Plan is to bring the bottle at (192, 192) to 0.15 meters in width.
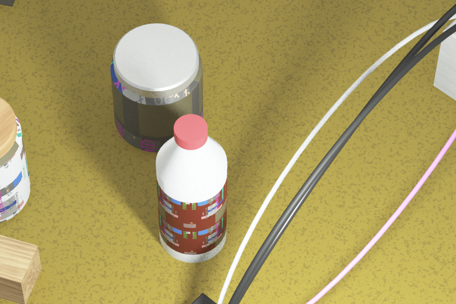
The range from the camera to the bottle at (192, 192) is 1.51 meters.
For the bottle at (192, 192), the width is 0.06 meters.
